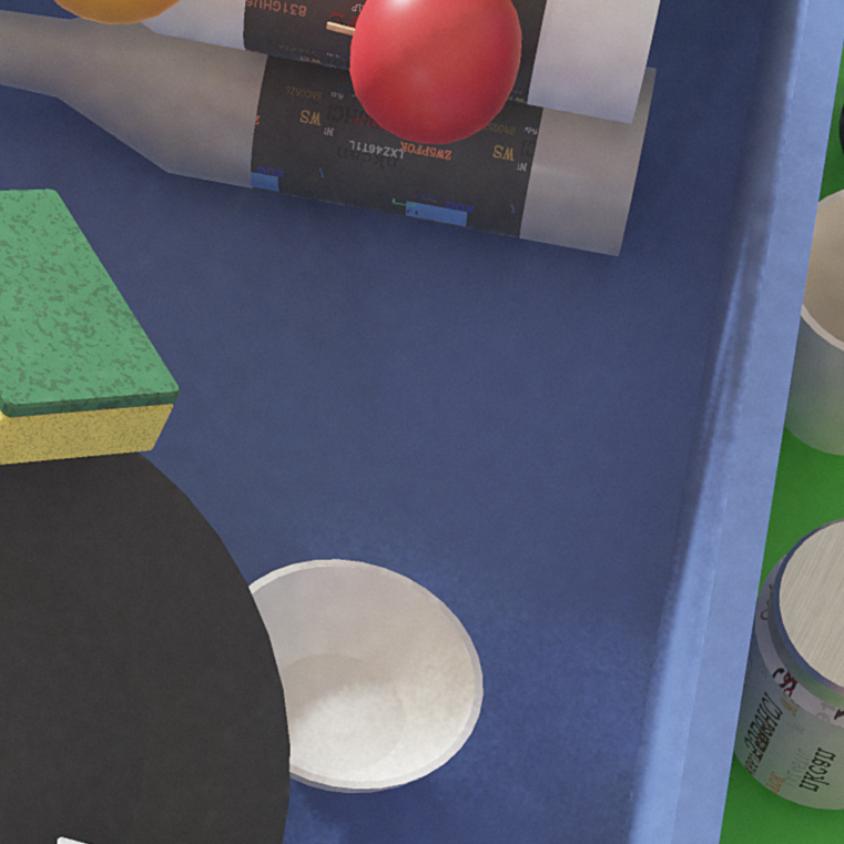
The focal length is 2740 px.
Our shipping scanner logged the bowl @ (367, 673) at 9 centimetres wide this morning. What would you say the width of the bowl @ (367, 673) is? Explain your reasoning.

True span = 9.0 cm, as given
Answer: 9.0 cm
